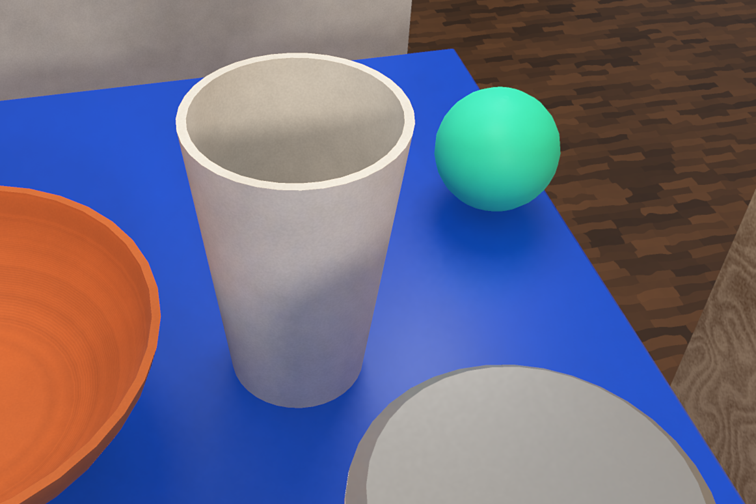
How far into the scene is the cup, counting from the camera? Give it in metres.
Relative to the camera, the cup sits at a depth of 0.261 metres.
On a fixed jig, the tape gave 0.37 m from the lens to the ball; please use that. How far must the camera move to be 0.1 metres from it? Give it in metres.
That would be 0.27 metres.
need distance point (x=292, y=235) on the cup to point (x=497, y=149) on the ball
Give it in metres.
From point (x=292, y=235) on the cup to point (x=497, y=149) on the ball it is 0.143 metres.
